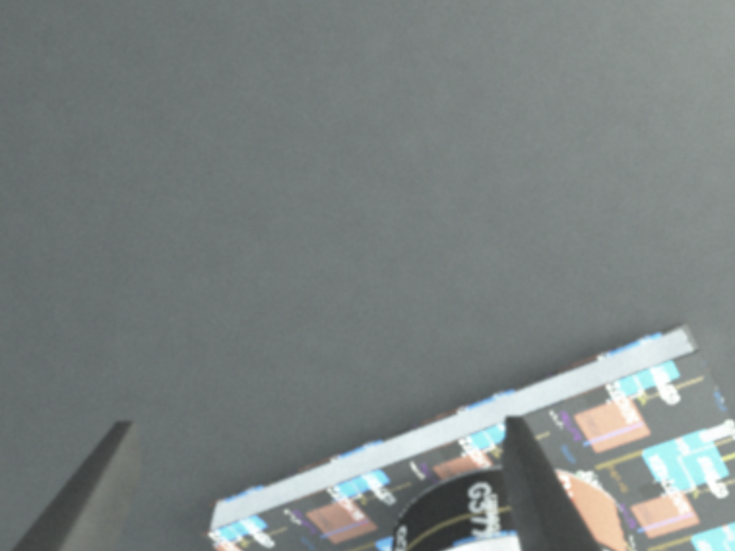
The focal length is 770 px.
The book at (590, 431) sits 25.5 centimetres from the camera.
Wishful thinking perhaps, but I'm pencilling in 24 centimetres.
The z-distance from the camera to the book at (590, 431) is 25.5 centimetres.
